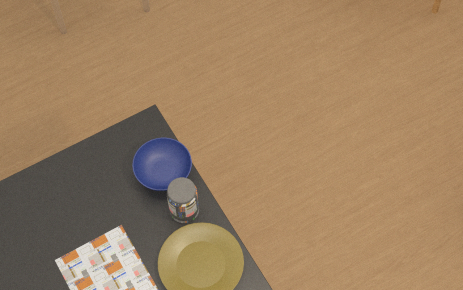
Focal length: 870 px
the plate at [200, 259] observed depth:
2.45 m.
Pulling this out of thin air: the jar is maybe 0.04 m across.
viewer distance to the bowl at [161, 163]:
2.6 m.
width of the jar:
0.08 m.
